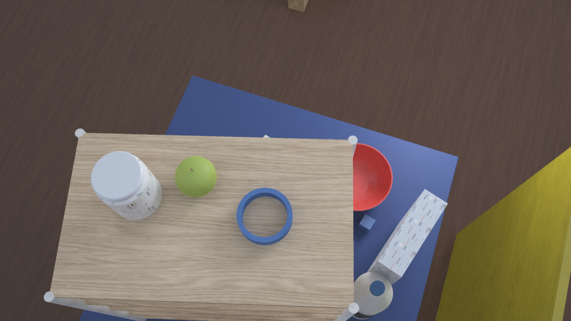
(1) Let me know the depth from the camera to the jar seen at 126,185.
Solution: approx. 79.6 cm
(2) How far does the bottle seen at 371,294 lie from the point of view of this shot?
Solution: approx. 110.6 cm
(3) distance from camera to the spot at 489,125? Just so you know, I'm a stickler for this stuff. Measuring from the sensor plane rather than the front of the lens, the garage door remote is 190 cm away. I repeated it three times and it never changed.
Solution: approx. 236.9 cm
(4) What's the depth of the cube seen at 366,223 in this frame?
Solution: approx. 142 cm
